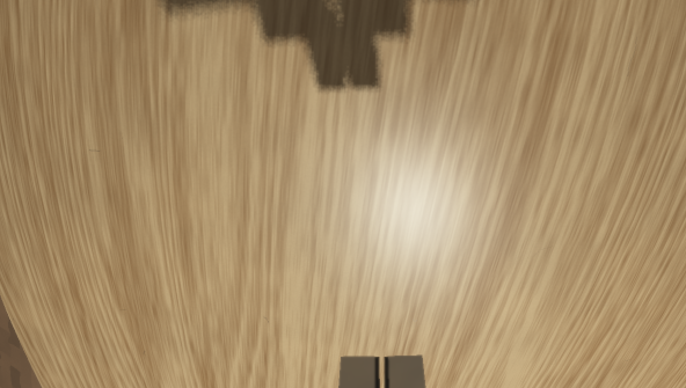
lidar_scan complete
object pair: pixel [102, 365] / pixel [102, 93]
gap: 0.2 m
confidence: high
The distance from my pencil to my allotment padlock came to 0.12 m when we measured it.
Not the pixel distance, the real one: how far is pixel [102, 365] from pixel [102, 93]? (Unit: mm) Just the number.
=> 200
